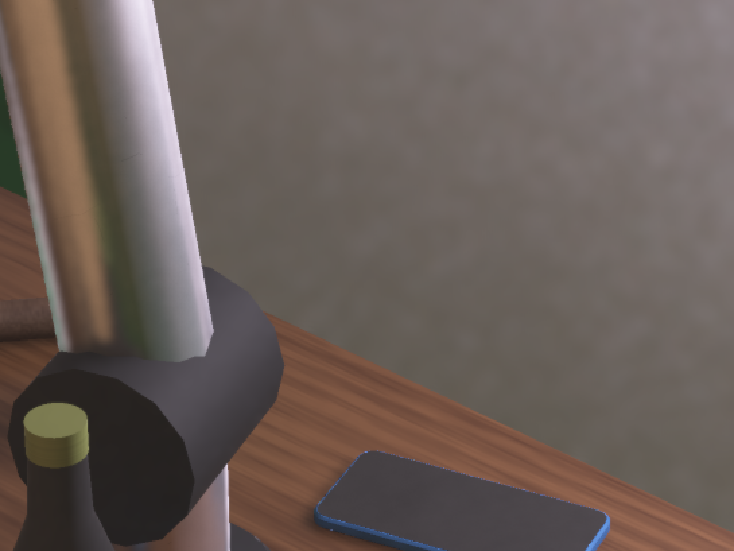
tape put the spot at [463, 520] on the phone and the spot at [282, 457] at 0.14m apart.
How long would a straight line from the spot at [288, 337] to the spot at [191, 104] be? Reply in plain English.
The spot at [288, 337] and the spot at [191, 104] are 0.58m apart.

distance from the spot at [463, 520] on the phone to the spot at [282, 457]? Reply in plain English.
Between the spot at [463, 520] on the phone and the spot at [282, 457], the distance is 0.14m.

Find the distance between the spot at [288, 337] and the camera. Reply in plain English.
Relative to the camera, the spot at [288, 337] sits at a depth of 2.42m.

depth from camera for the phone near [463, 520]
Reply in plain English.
Seen from the camera, the phone near [463, 520] lies at a depth of 2.22m.

